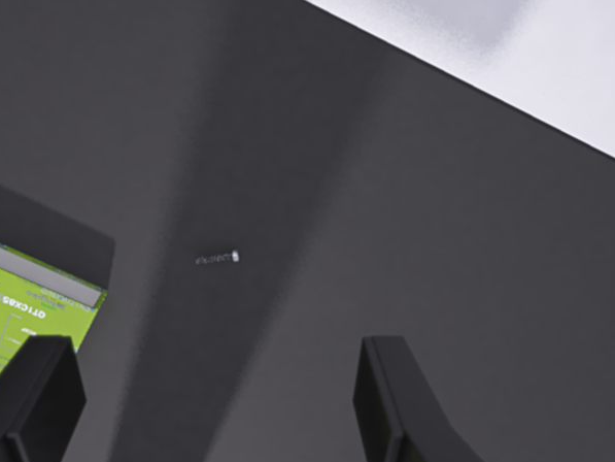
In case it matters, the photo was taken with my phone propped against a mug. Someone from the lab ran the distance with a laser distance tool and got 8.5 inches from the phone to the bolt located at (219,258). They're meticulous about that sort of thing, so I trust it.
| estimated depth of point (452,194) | 8.5 inches. |
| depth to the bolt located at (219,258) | 8.5 inches. |
